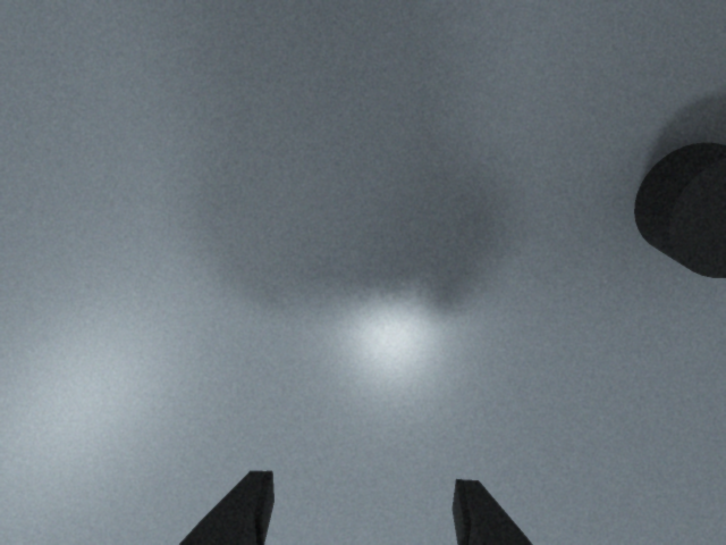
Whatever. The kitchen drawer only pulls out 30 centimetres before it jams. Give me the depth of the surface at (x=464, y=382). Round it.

20 centimetres

